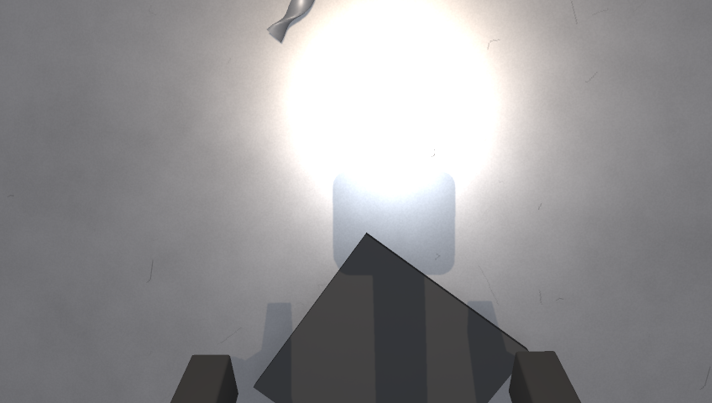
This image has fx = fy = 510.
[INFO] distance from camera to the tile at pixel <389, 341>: 0.21 m
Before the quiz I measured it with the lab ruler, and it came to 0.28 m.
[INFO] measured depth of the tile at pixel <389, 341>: 0.28 m
